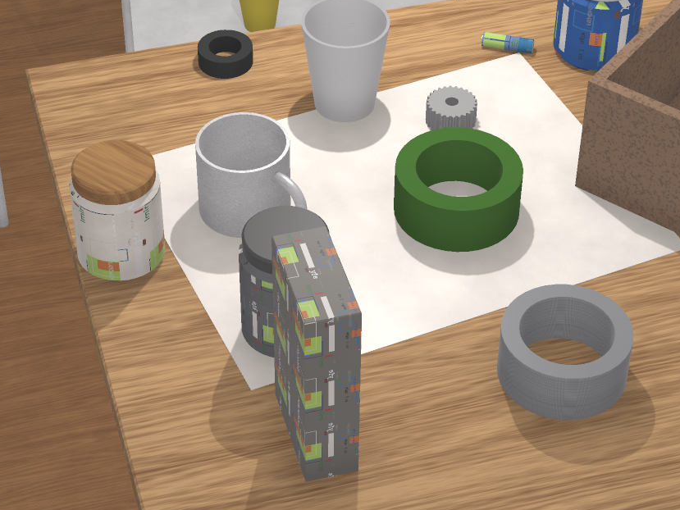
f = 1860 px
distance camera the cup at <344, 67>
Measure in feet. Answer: 5.5
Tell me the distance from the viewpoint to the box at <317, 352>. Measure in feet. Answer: 4.4
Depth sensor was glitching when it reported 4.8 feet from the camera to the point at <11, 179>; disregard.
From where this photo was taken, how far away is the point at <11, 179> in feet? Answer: 10.2
